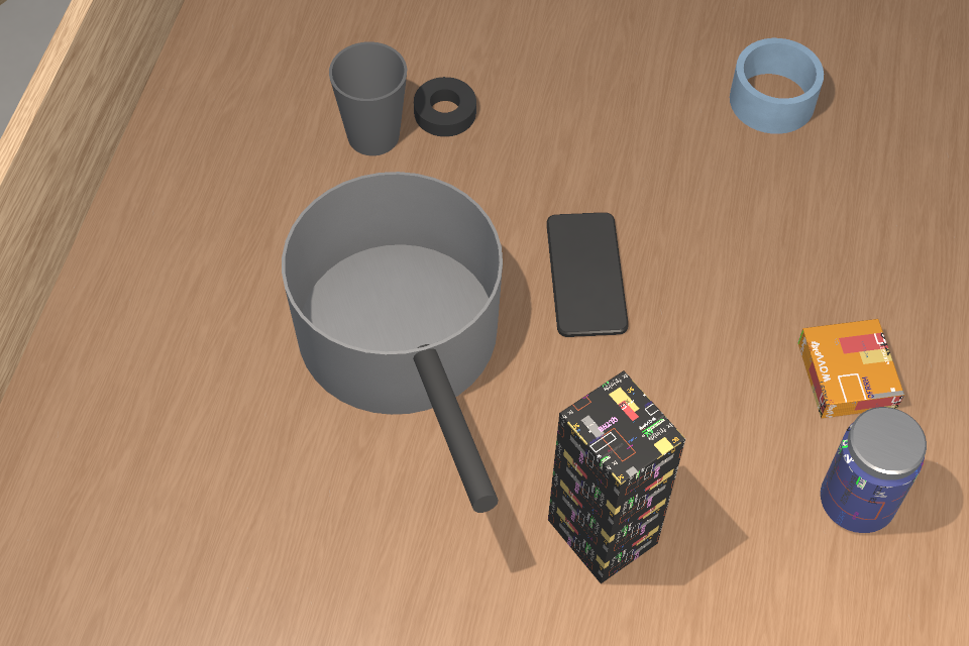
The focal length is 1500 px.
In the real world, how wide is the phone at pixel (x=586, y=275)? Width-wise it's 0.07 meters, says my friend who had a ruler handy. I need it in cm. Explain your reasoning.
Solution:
True size ≈ 7.0 cm (your figure)
Answer: 7.0 cm
